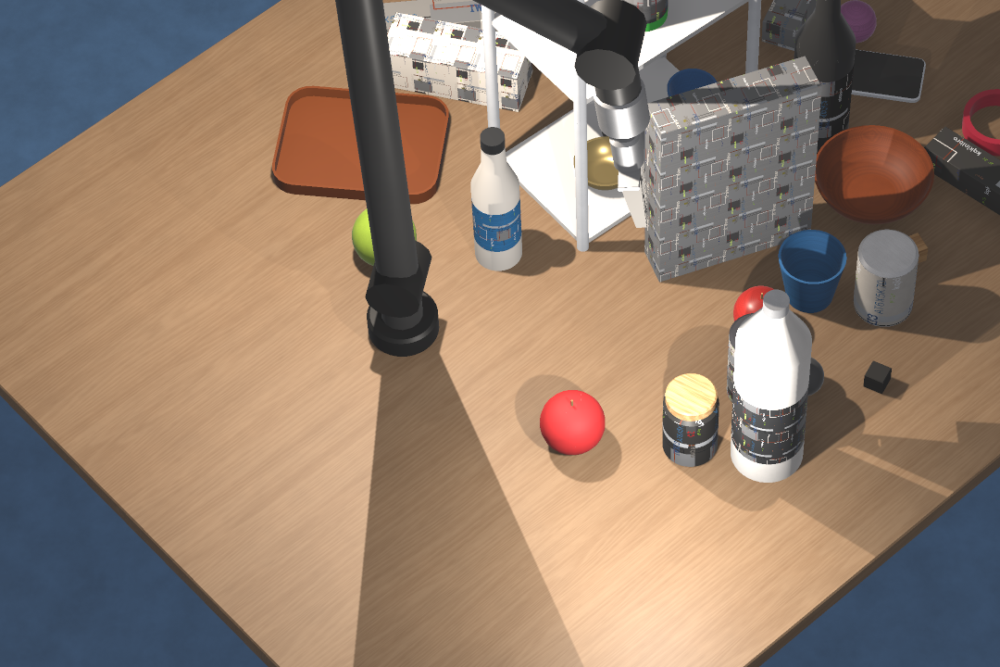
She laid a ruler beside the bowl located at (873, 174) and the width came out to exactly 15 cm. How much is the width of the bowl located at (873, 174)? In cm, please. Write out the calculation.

True size ≈ 15.0 cm (from the question)
There's nothing to calculate: the width is 15.0 cm.
